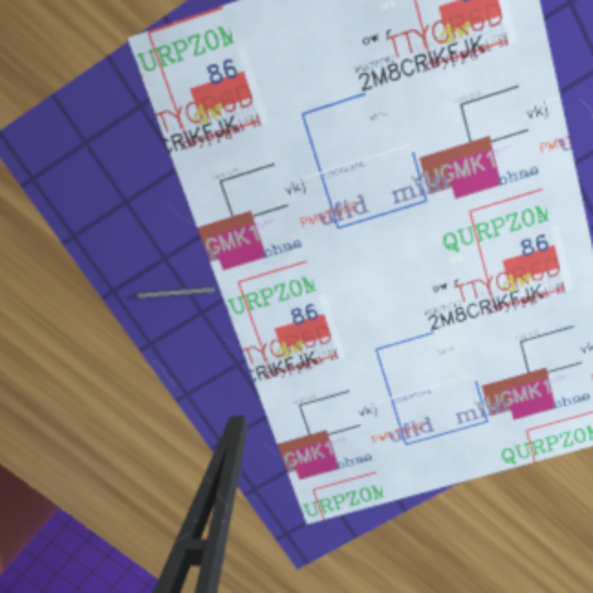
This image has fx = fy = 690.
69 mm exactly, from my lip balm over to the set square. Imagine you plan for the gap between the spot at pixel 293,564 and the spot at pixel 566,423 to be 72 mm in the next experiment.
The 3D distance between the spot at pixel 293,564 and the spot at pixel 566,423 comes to 196 mm.
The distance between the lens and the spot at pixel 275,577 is 443 mm.
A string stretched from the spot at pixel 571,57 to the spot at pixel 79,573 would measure 1291 mm.
